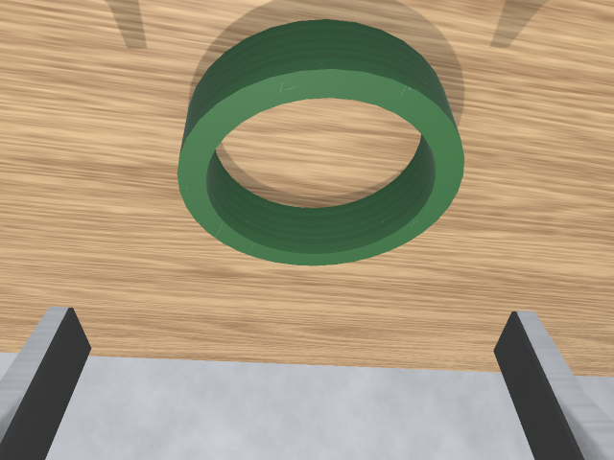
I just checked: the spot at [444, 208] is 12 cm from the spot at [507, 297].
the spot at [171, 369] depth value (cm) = 44
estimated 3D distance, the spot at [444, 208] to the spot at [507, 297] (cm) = 12
